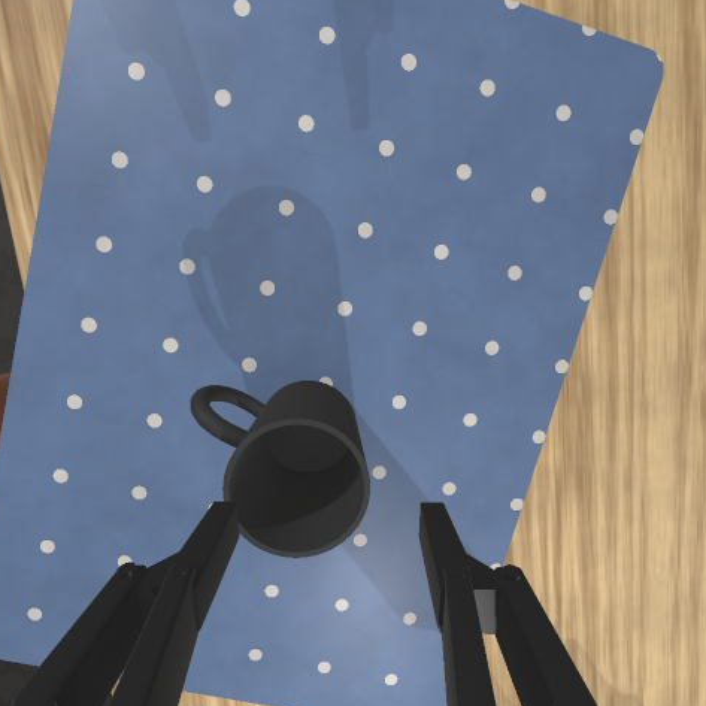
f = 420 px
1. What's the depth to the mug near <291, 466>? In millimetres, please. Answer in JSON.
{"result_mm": 299}
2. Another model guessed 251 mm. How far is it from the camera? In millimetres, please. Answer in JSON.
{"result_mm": 299}
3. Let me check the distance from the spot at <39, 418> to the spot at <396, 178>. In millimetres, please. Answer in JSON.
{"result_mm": 298}
